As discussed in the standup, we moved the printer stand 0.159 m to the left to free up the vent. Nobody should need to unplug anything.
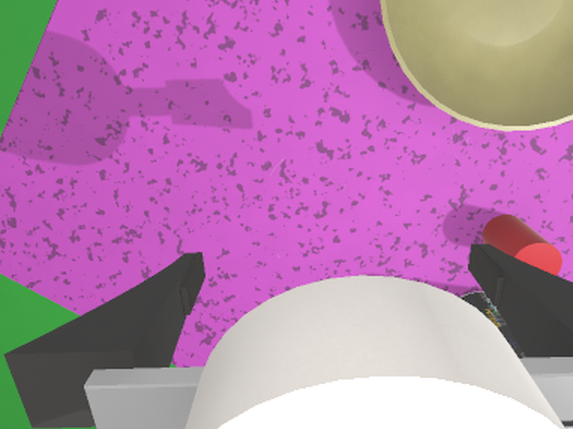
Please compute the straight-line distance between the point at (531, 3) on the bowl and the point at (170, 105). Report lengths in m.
Approximately 0.25 m.
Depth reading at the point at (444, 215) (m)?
Approximately 0.305 m.
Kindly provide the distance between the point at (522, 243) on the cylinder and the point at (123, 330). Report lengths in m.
Approximately 0.25 m.
